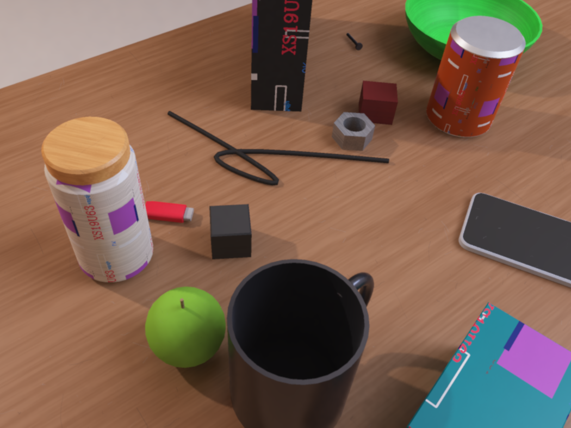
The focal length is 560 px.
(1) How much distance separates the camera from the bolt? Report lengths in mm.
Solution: 727 millimetres.
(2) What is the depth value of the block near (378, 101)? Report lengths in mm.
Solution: 616 millimetres.
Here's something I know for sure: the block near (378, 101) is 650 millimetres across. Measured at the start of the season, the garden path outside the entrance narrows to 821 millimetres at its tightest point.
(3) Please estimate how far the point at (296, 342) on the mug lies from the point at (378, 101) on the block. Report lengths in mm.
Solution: 296 millimetres.
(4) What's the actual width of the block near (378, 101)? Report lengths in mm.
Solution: That 650 millimetres doesn't fit this picture. I'd estimate 41 millimetres.
